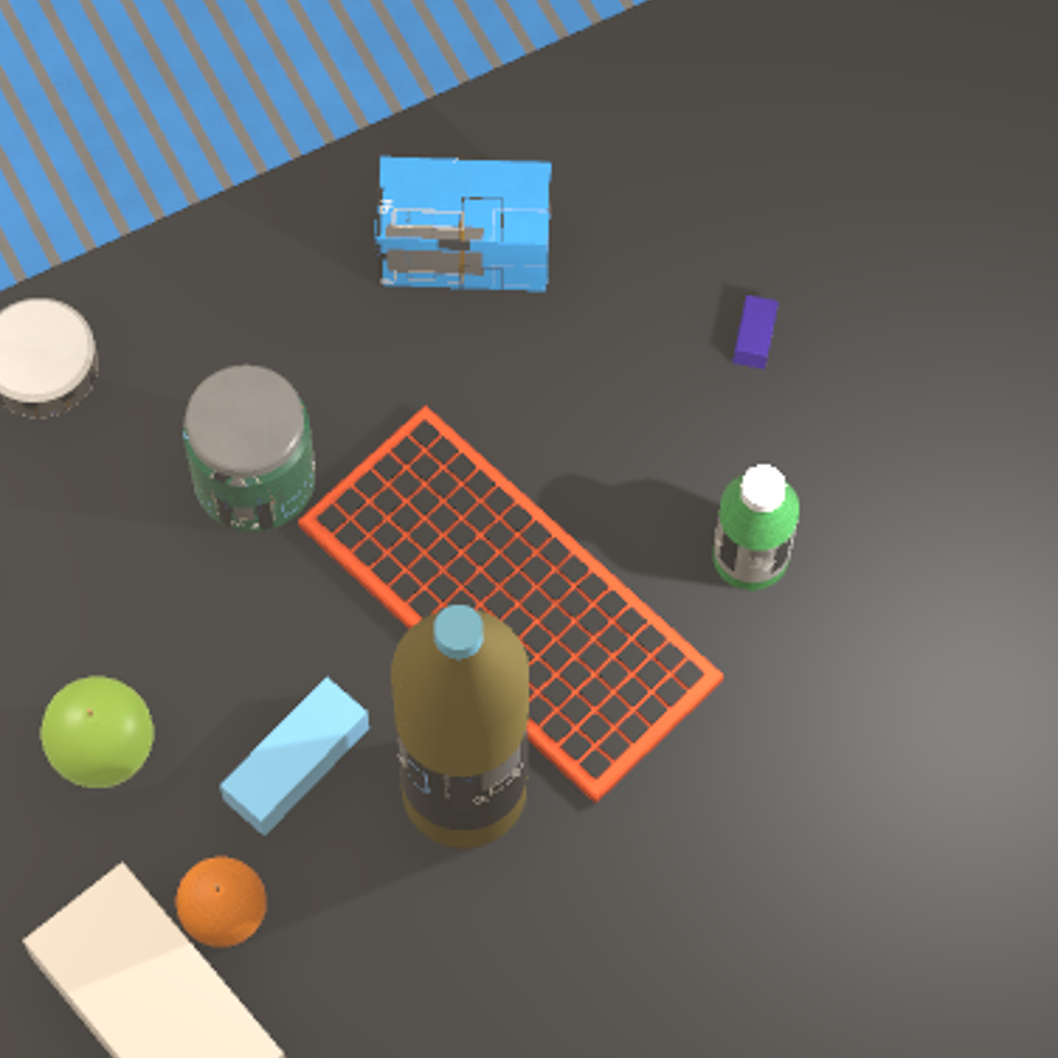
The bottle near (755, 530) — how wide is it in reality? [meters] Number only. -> 0.05
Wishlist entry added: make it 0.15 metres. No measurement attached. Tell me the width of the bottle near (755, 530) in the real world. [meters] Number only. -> 0.05
